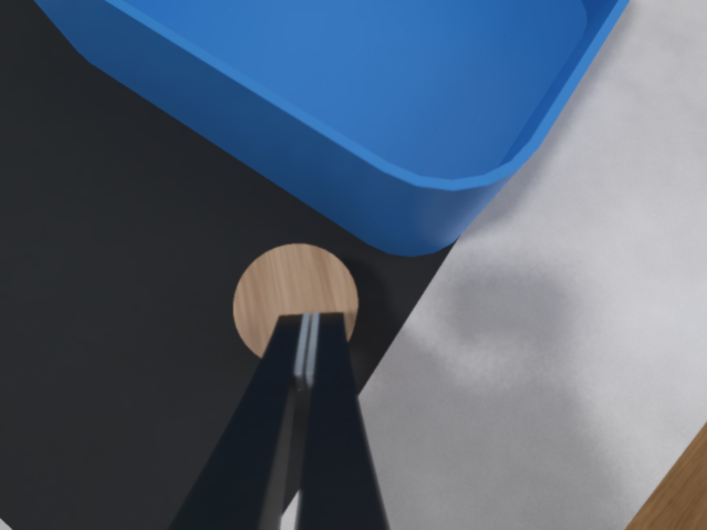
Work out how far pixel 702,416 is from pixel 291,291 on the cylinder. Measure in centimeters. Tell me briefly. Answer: Straight-line distance, pixel 291,291 on the cylinder to pixel 702,416: 16.7 cm.
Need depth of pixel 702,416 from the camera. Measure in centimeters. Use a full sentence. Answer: Pixel 702,416 is at a depth of 13.8 cm.
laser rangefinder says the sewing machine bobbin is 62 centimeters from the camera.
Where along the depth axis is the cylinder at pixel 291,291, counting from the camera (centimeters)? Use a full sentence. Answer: The camera sees the cylinder at pixel 291,291 at a depth of 11 cm.
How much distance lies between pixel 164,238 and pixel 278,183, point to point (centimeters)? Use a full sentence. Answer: Between pixel 164,238 and pixel 278,183, the distance is 5.4 cm.
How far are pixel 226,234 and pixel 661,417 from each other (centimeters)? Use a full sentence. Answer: As the crow flies, pixel 226,234 to pixel 661,417 is 19.1 cm.
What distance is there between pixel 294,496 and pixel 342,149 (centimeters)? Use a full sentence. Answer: Taking depth into account, pixel 294,496 and pixel 342,149 are 12 cm apart.
